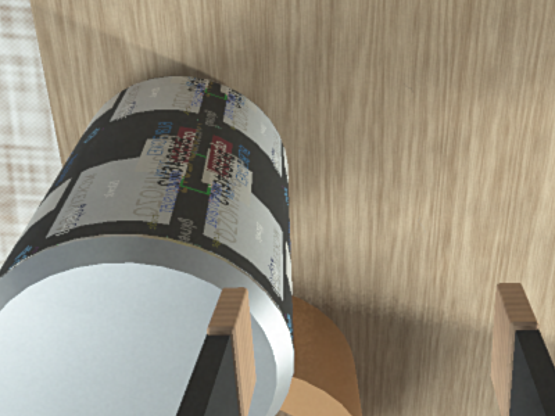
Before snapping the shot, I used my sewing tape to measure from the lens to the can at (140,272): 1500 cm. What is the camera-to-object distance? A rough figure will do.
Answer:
I think there's been a mix-up: it looks like 15 cm, not 1500 cm.
